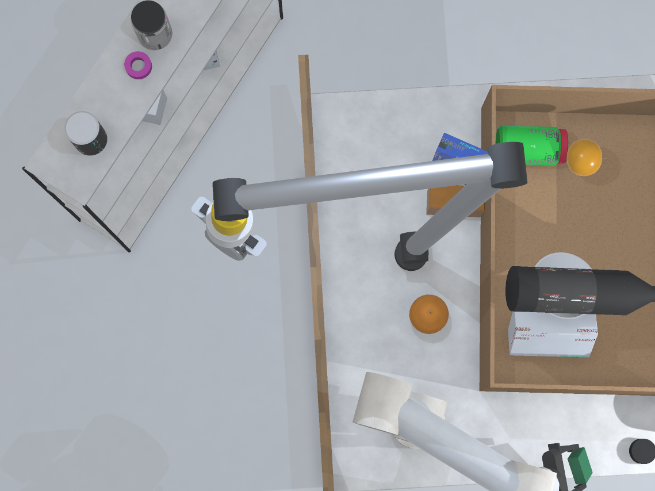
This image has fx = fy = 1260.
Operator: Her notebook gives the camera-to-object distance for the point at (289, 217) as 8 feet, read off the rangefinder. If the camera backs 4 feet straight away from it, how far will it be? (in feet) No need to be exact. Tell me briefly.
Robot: Going by the figure you gave, it's 12 feet.
